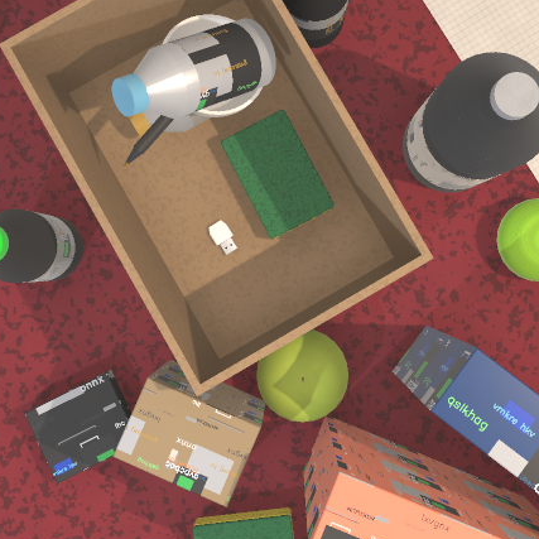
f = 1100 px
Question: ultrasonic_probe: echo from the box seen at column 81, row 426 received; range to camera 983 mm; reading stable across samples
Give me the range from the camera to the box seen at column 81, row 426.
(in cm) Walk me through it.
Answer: Depth ≈ 98.3 cm (from the question)
There's nothing to calculate: the depth is 98.3 cm.
